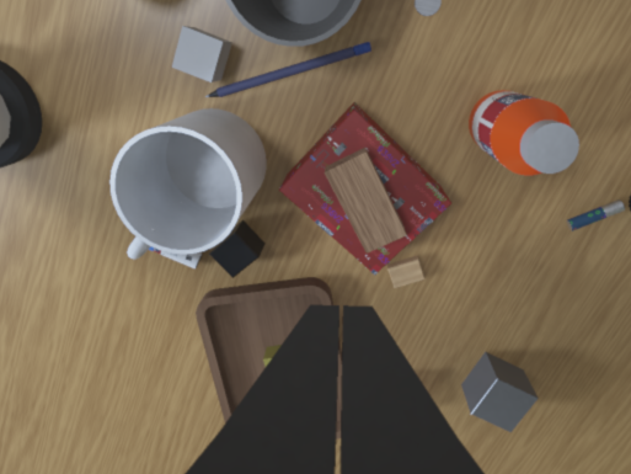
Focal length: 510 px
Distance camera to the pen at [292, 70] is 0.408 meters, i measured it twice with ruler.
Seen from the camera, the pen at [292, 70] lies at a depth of 0.408 meters.
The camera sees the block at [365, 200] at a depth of 0.372 meters.
